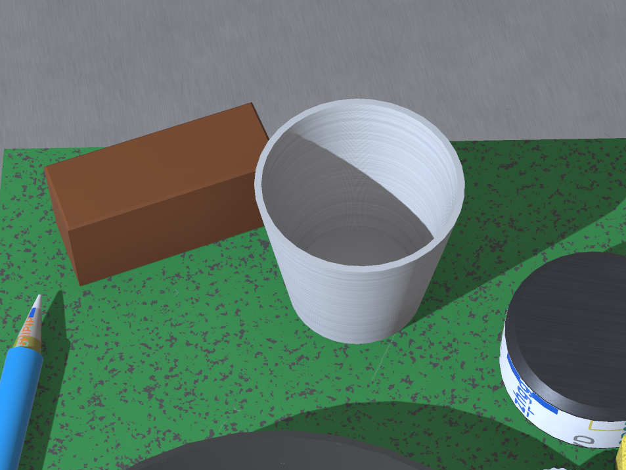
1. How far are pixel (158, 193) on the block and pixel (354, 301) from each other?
10.4 cm
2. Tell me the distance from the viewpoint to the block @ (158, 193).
78 cm
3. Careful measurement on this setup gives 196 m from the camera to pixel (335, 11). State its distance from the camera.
About 196 cm, going by the photo. Is 196 m a typo?
